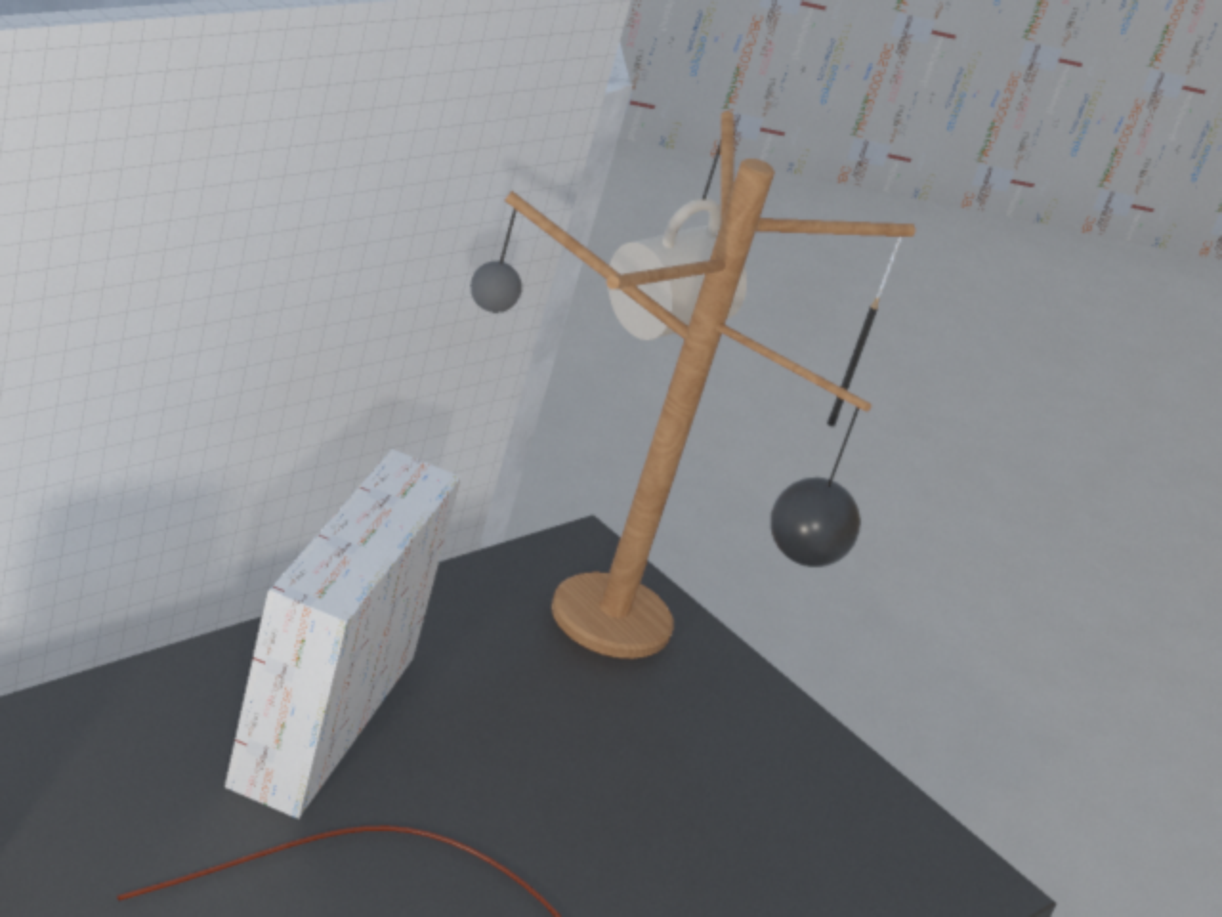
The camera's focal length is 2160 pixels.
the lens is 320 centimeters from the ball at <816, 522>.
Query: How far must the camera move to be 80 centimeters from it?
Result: 240 centimeters
